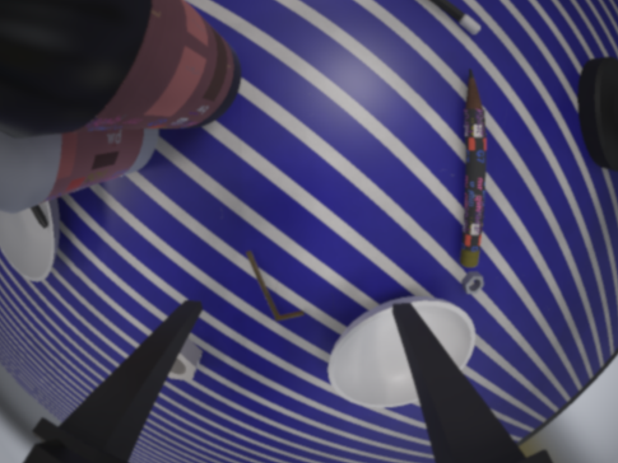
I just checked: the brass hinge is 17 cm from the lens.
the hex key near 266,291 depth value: 15.8 cm.
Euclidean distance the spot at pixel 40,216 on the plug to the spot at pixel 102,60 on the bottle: 19 cm.
